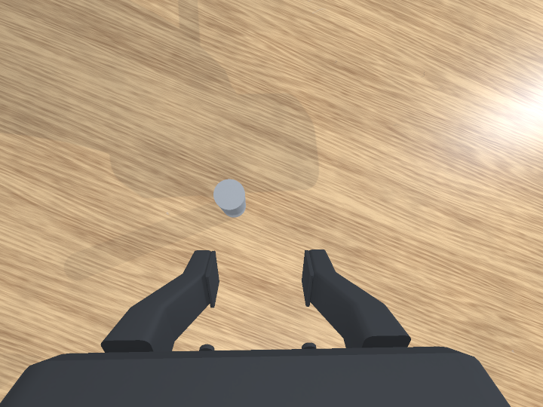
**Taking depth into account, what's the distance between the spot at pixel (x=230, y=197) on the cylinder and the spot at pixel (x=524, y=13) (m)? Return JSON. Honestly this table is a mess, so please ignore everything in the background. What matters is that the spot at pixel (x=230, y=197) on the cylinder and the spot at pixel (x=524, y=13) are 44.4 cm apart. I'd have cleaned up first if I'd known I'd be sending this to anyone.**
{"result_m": 0.444}

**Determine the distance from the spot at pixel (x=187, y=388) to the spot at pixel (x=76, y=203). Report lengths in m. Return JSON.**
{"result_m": 0.23}

